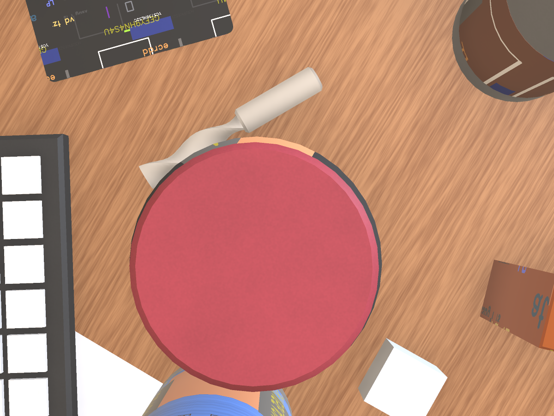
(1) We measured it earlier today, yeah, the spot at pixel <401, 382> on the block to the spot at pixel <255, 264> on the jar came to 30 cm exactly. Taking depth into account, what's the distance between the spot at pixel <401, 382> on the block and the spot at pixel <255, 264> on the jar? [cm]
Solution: 30 cm
